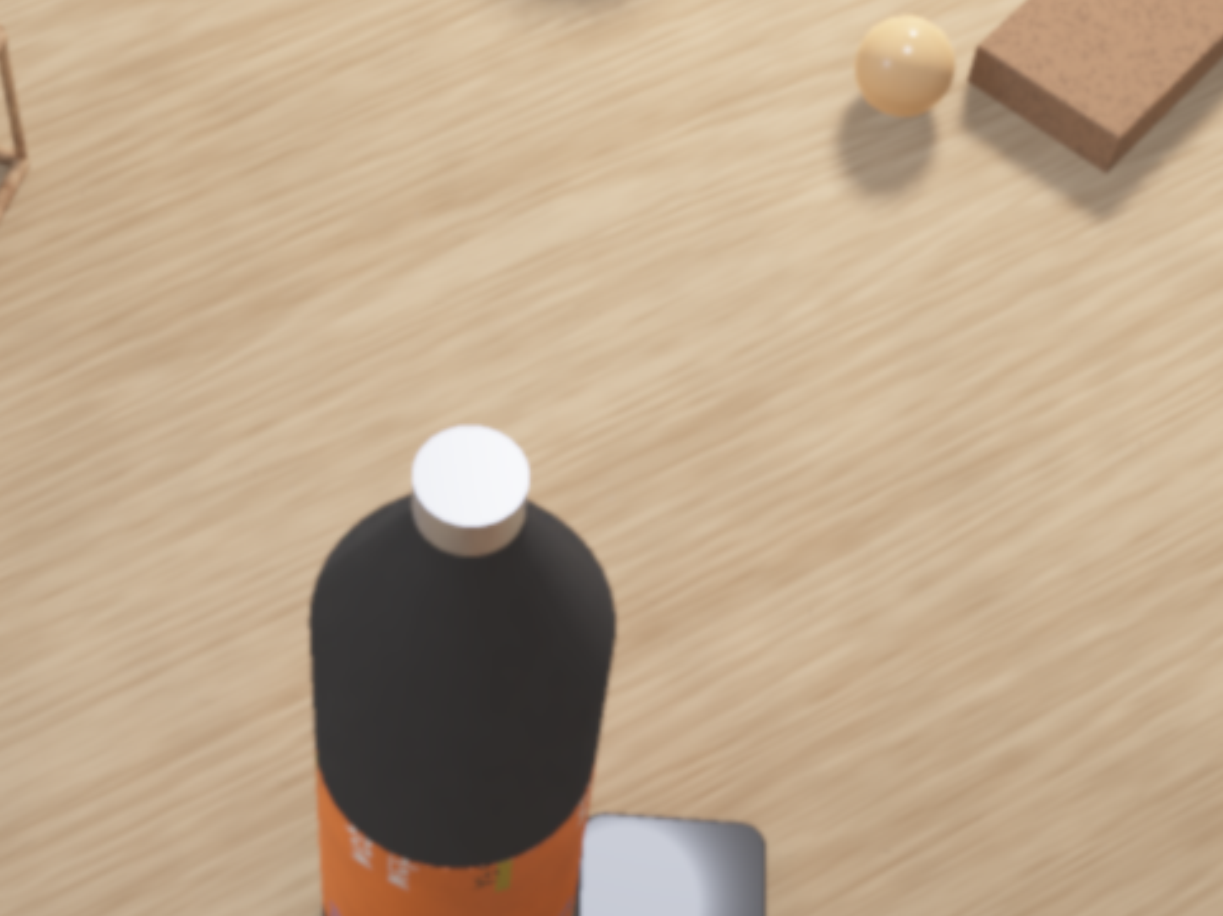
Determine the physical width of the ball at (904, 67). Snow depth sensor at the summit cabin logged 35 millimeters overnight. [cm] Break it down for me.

Distance from the camera ~ 113.1 cm
Endpoints: (856, 67), (952, 67)
Apparent span = 952 - 856 = 96 px
Focal length ~ 2660 px
True span = distance from the camera * apparent span / focal length = 113.1 * 96 / 2660 = 4.1 cm
